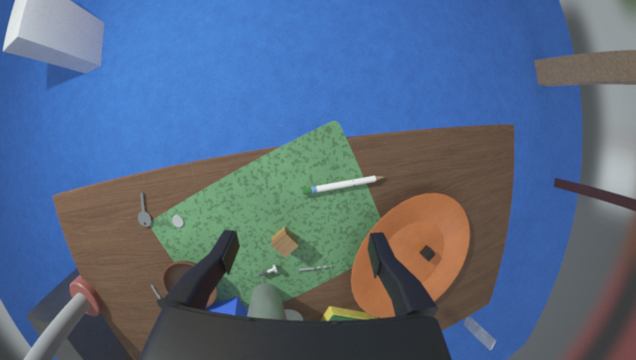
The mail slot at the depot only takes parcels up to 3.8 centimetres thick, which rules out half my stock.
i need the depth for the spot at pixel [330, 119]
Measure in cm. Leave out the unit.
120.5
